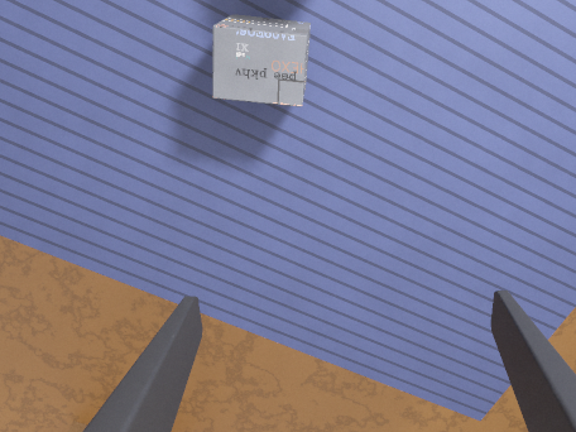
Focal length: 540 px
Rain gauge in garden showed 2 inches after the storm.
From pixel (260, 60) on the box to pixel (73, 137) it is 9.2 inches.
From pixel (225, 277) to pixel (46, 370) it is 62.3 inches.
